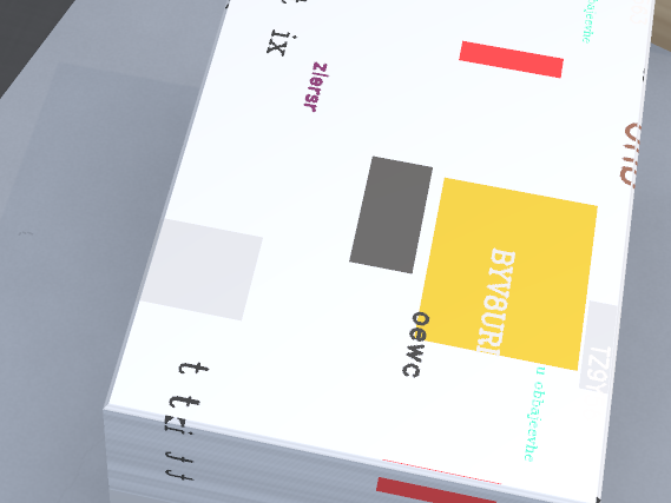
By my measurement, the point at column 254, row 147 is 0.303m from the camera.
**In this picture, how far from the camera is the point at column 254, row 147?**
0.303m

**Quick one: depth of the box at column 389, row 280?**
around 0.289m

